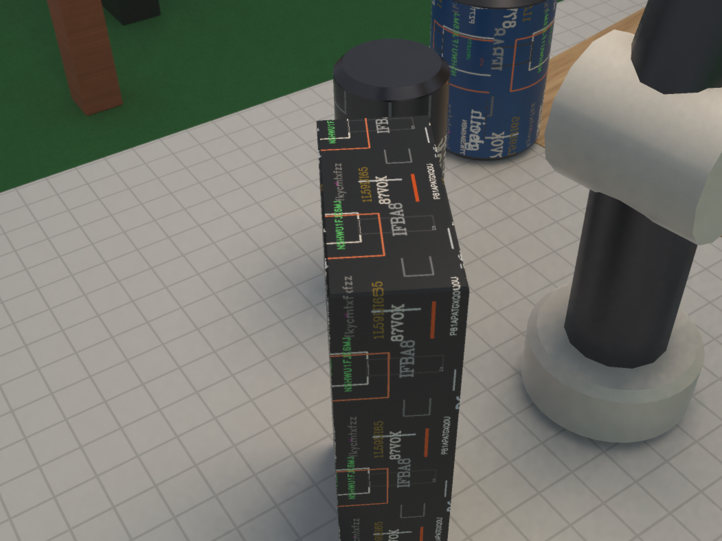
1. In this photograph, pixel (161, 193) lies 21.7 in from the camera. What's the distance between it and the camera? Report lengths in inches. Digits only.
21.7
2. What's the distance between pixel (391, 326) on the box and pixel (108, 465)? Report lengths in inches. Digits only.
8.3
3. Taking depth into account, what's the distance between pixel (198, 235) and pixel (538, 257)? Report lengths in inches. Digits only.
7.5
